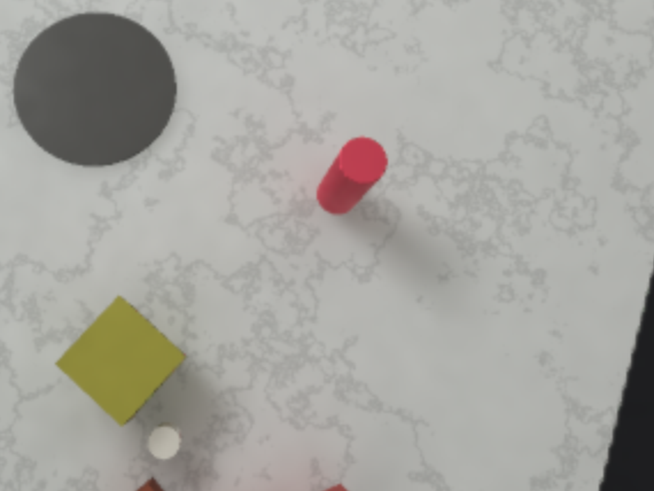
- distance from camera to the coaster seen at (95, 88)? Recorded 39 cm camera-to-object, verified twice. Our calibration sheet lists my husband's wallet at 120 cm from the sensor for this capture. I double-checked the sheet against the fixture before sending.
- 39 cm
